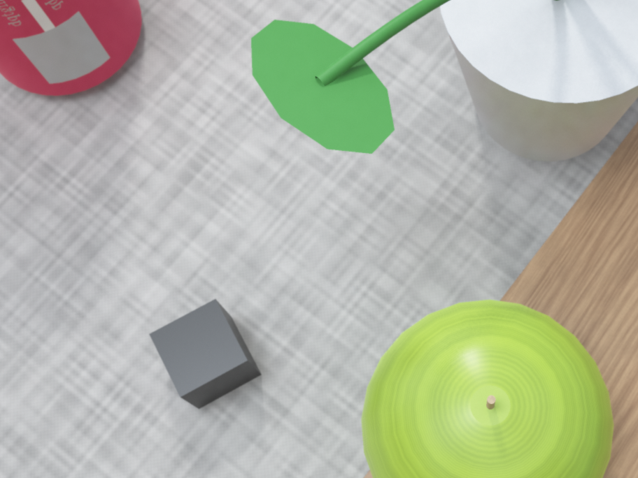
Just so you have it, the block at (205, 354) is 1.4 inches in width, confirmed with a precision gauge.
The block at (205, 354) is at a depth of 17.4 inches.
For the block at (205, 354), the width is 1.4 inches.
